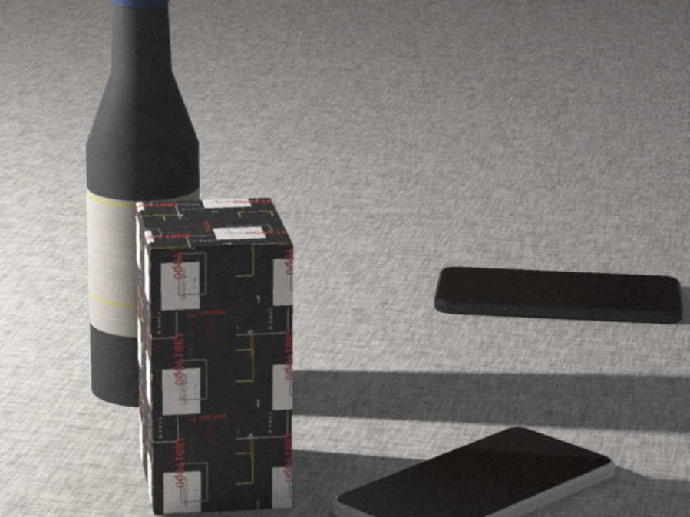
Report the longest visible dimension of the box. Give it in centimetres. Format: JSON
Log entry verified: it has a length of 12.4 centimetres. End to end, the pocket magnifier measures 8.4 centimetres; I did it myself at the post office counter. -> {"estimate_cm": 12.4}
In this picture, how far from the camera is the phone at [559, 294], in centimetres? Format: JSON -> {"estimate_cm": 113.1}
